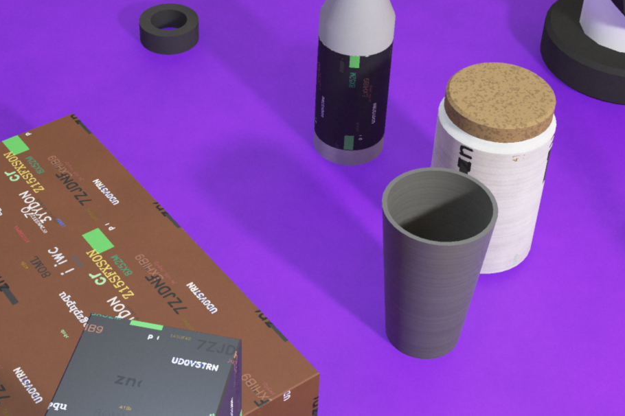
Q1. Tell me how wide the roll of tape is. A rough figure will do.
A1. 2 inches

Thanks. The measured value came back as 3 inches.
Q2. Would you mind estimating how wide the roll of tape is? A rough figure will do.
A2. 3 inches

